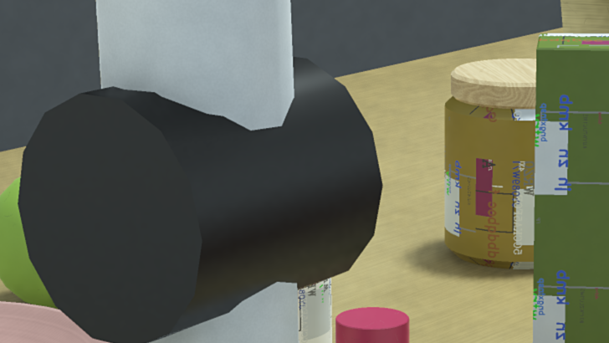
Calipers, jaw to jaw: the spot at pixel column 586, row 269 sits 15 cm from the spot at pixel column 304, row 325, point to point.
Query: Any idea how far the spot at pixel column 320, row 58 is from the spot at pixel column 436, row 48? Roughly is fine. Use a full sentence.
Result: In the real scene, the spot at pixel column 320, row 58 and the spot at pixel column 436, row 48 are separated by 21 cm, point to point.
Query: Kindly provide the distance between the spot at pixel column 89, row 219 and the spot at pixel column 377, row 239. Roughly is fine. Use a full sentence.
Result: Measured point to point, the spot at pixel column 89, row 219 and the spot at pixel column 377, row 239 are 56 cm apart.
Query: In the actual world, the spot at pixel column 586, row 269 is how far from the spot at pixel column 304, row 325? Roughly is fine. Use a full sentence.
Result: Between the spot at pixel column 586, row 269 and the spot at pixel column 304, row 325, the distance is 15 cm.
